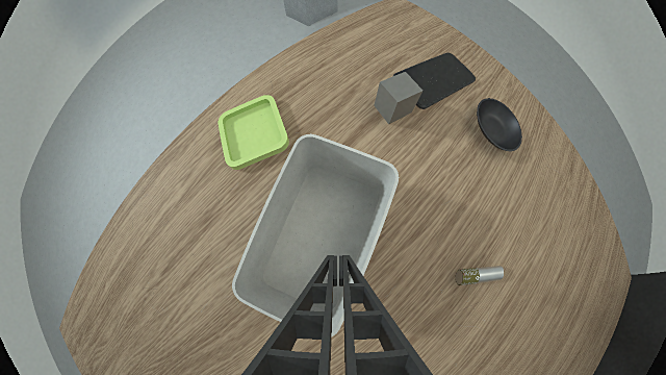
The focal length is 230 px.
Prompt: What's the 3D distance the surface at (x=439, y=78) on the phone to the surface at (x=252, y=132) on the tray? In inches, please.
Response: 12.2 in

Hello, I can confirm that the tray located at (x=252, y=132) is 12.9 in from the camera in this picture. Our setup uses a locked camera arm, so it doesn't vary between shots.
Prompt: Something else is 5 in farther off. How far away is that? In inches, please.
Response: 17.9 in

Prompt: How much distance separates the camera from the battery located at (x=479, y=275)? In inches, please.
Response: 9.8 in

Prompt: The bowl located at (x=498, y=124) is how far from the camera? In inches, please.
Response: 13 in

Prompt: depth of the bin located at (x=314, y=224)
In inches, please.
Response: 11.5 in

